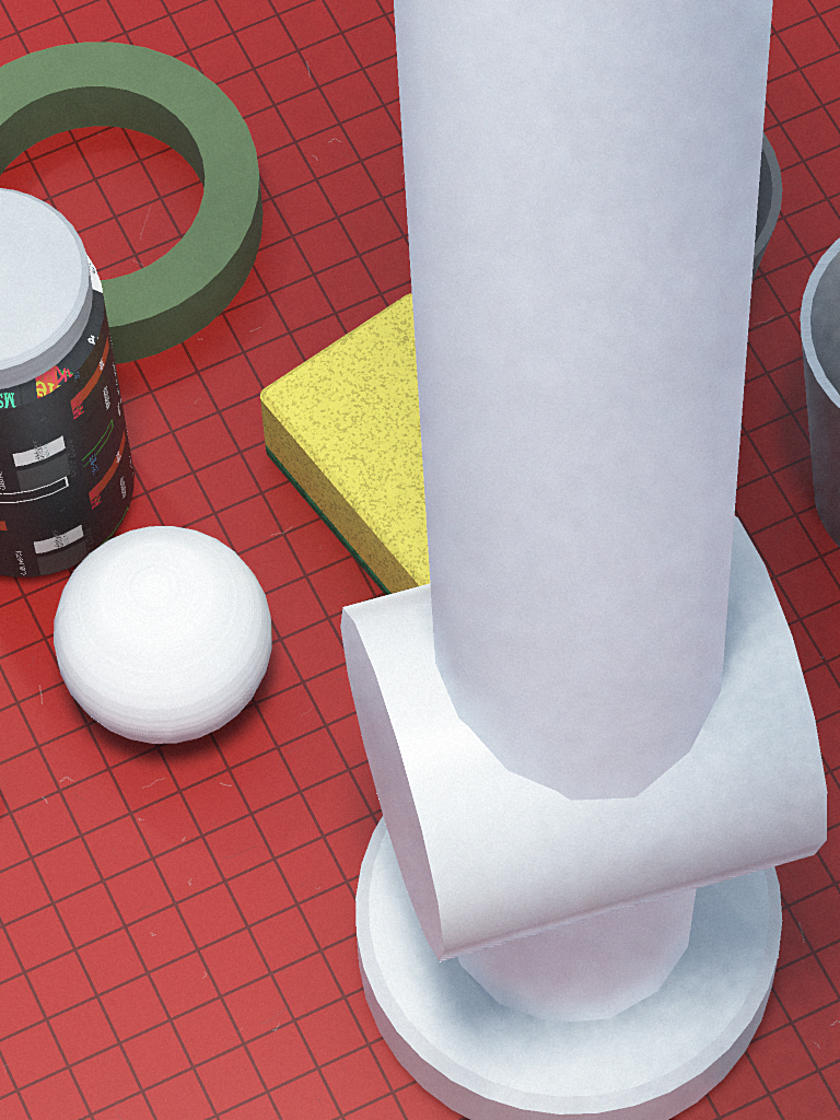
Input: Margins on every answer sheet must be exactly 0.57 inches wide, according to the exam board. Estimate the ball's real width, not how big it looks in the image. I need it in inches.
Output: 2.6 inches
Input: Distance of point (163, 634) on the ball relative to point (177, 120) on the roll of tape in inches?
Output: 8.4 inches
